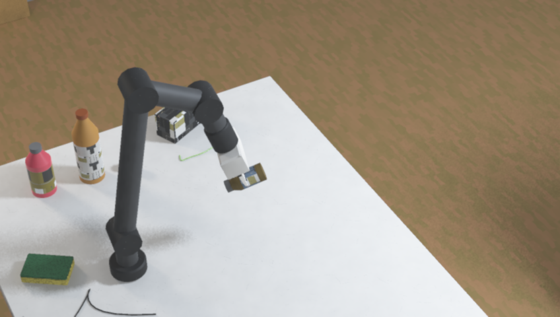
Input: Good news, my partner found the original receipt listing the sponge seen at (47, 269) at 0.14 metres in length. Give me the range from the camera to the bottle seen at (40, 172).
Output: ~2.97 metres
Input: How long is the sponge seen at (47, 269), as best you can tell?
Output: 0.14 metres
